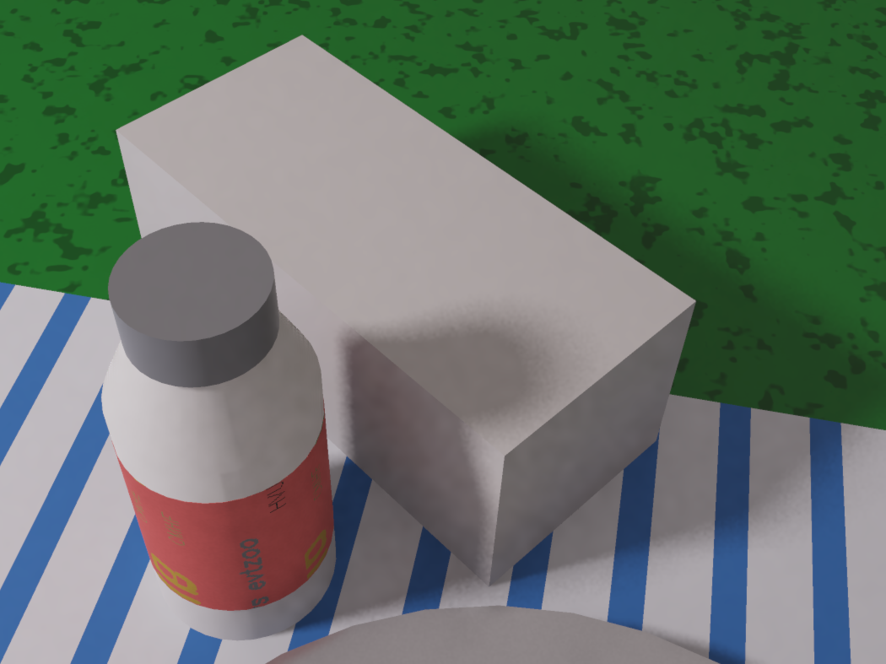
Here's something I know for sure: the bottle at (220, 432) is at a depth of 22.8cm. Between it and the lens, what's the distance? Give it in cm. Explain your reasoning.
Distance from the camera = 22.8 cm (your figure)
No estimate is needed, so the answer is 22.8 cm.
